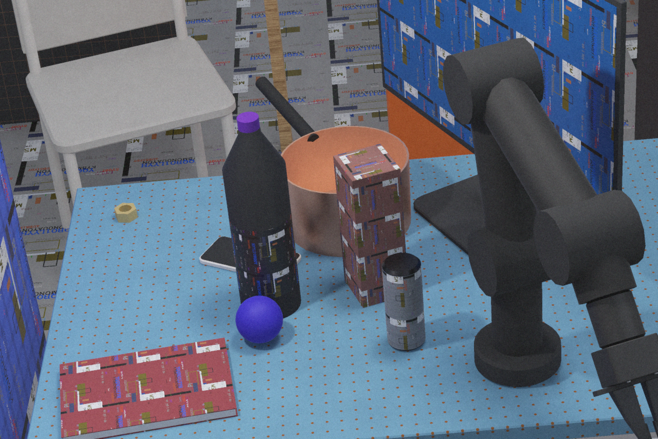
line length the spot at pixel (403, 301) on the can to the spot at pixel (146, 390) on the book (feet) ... 1.2
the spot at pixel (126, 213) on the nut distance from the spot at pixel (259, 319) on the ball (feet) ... 1.4
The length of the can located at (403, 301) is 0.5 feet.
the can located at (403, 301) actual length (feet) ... 0.5
